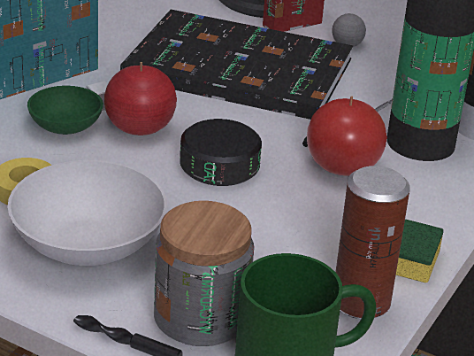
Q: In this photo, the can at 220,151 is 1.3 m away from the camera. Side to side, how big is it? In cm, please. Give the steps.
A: Depth = 130.0 cm, as given
Opposite edges: (180, 152), (260, 152)
Size in the image = 260 - 180 = 80 px
Focal length: about 1190 px
Physical size = depth * size in the image / focal length = 130.0 * 80 / 1190 = 8.7 cm
